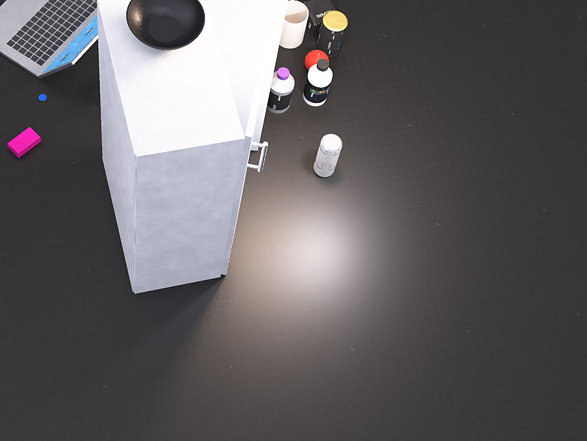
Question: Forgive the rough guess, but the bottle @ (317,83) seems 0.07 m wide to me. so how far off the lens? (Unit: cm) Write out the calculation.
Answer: Actual size ≈ 5.8 cm
Opposite edges: (307, 79), (329, 85)
Size in the image = √((329 - 307)² + (85 - 79)²) = 23 px
Focal length ≈ 1150 px
Depth = focal length × actual size / size in the image = 1150 × 5.8 / 23 = 290.0 cm
